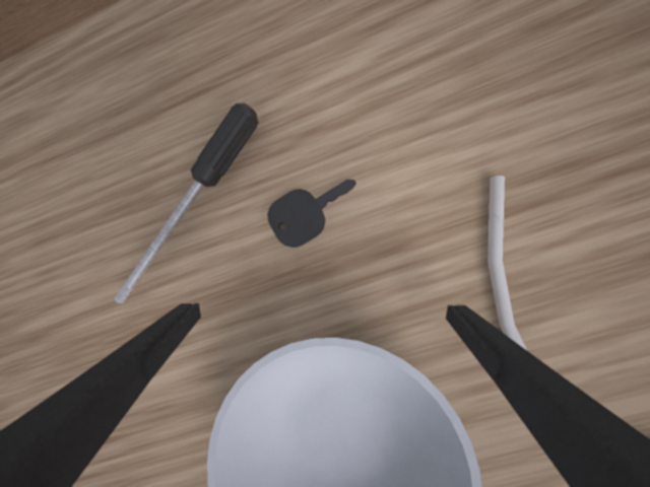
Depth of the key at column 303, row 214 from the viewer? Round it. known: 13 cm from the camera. 13 cm, going by the figure you gave.
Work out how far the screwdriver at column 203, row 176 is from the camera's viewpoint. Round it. That's 13 cm.
